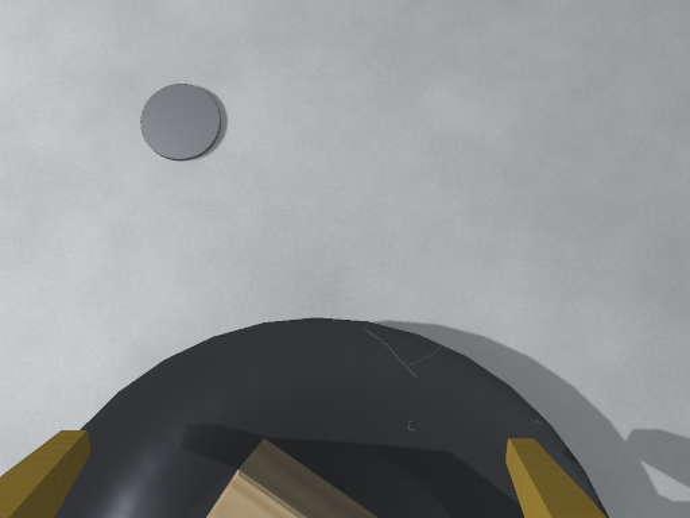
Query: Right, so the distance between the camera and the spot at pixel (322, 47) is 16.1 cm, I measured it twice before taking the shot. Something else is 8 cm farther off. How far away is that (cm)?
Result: 24.1
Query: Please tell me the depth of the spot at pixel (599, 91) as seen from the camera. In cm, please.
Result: 16
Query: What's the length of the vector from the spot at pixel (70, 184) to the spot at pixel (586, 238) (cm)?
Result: 13.5
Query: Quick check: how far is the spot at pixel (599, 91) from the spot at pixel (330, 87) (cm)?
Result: 7.3
